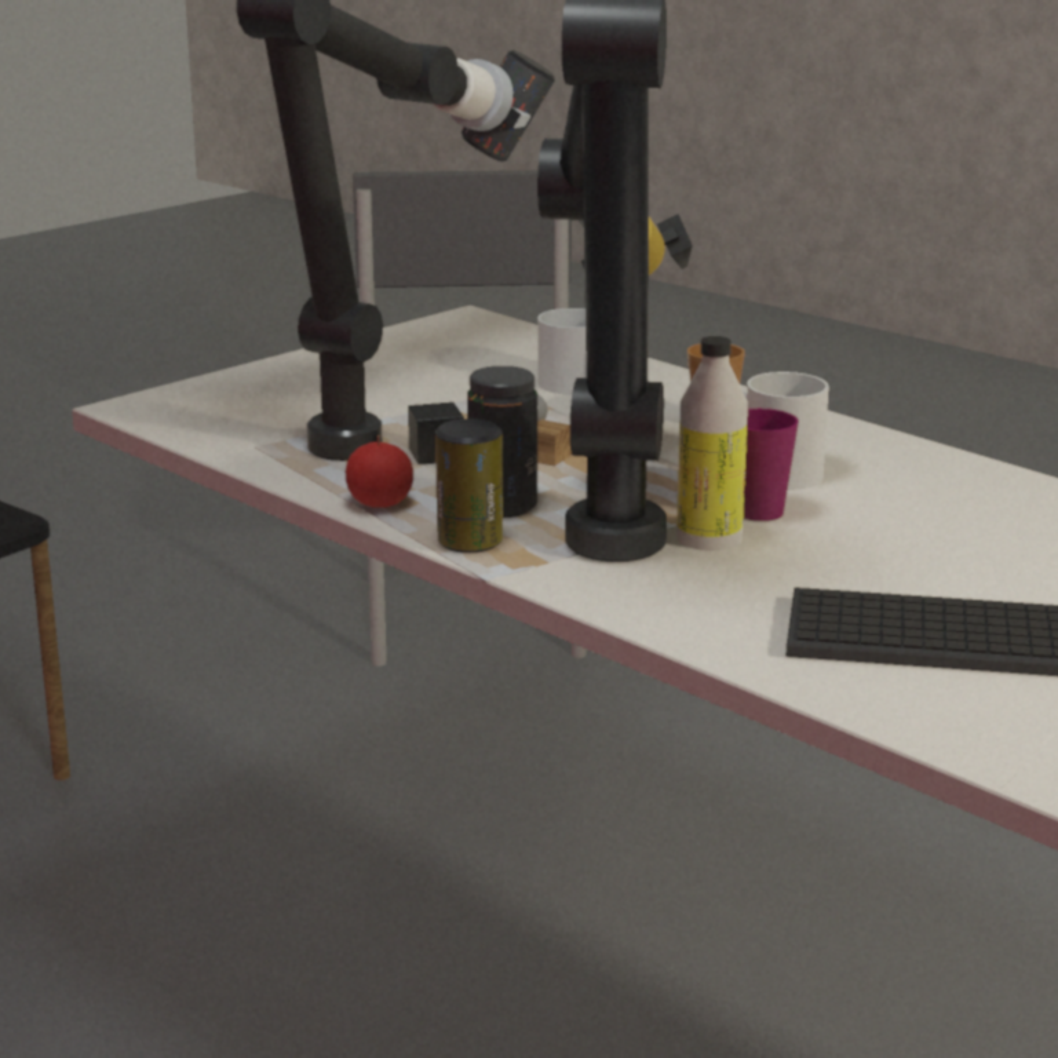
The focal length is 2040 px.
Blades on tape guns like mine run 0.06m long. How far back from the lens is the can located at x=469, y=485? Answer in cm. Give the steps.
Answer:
True size ≈ 13.3 cm
Opposite edges: (469, 419), (469, 553)
Size in pixels = 553 - 419 = 134 px
Depth = focal length · true size / size in pixels = 2040 · 13.3 / 134 = 202.5 cm
